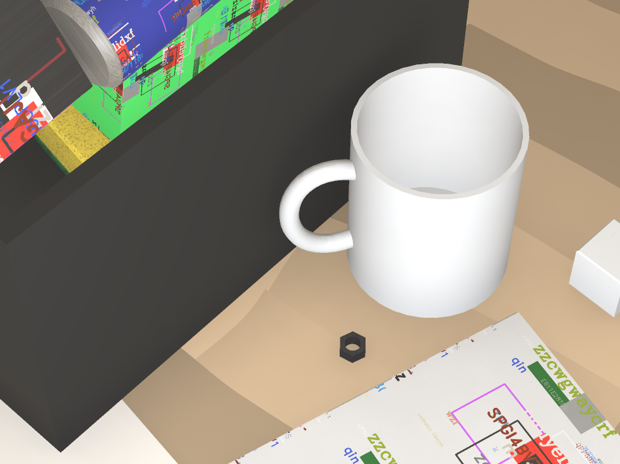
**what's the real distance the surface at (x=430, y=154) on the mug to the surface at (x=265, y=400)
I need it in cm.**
16 cm

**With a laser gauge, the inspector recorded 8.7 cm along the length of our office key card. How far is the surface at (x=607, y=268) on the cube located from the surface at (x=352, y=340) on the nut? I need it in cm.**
13.3 cm

